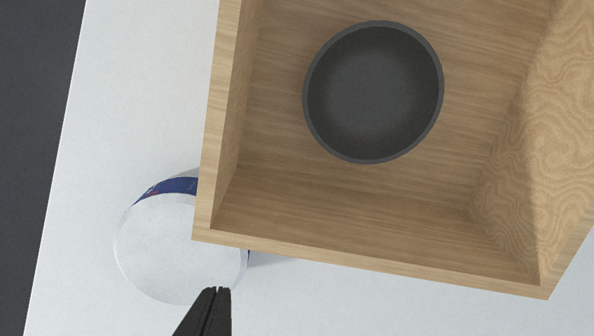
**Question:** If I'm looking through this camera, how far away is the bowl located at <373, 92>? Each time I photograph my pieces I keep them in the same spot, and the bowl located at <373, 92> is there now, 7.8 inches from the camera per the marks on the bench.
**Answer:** The bowl located at <373, 92> is at a depth of 7.8 inches.

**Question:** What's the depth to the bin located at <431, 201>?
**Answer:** In camera coordinates, the bin located at <431, 201> has a depth of 9 inches.

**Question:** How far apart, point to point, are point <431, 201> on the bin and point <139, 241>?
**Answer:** Straight-line distance, point <431, 201> on the bin to point <139, 241>: 7.6 inches.

